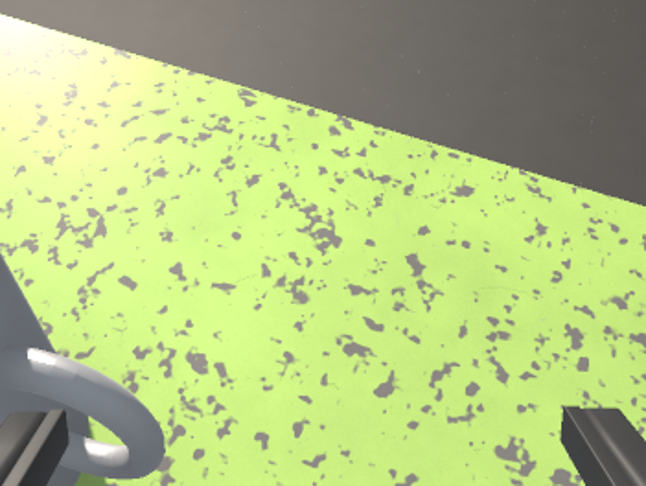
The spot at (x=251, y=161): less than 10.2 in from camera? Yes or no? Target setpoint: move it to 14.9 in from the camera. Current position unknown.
no
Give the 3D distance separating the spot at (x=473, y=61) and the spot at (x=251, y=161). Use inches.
roughly 52.8 in
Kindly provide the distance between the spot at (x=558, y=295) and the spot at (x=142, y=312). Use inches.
About 6.5 in apart.
